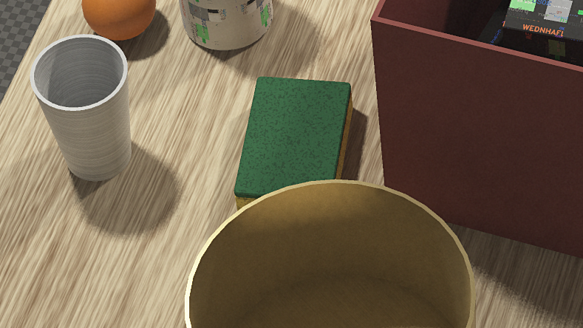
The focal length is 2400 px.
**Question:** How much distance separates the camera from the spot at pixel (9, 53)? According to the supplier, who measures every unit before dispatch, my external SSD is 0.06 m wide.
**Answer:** ~3.03 m

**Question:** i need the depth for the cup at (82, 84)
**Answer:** ~1.86 m

